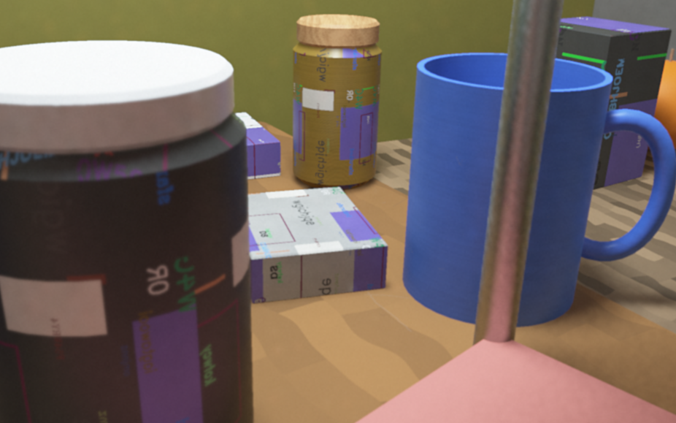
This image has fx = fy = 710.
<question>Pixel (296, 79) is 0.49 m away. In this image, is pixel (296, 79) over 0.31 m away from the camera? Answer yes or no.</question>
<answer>yes</answer>
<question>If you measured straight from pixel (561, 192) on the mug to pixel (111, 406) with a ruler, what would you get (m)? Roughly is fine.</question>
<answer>0.21</answer>
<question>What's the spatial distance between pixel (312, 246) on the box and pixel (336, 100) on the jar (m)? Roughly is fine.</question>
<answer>0.15</answer>
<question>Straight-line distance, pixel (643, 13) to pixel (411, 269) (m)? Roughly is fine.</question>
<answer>3.13</answer>
